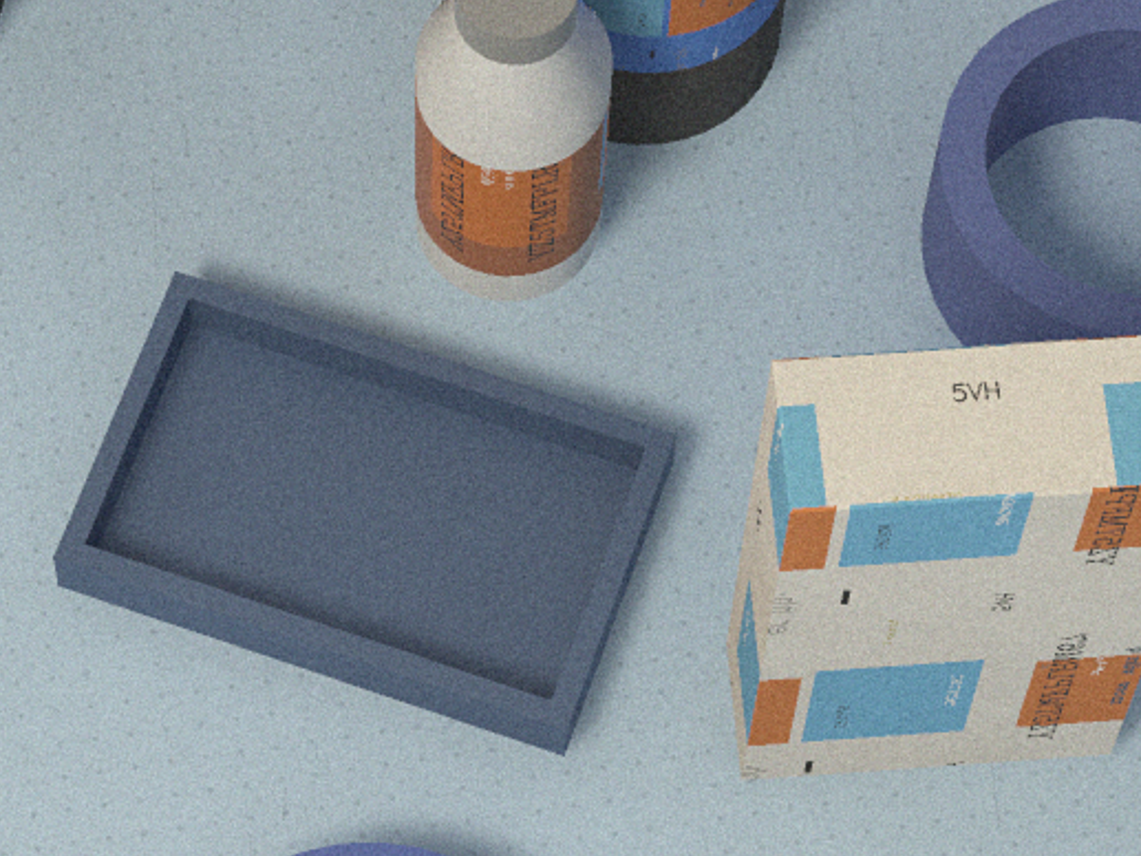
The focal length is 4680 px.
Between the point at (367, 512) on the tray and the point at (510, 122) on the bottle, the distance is 0.116 metres.
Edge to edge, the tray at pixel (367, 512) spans 0.088 metres.
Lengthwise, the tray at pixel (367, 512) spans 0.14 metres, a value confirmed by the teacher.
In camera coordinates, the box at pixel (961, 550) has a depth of 1.061 metres.
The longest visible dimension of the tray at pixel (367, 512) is 0.14 metres.
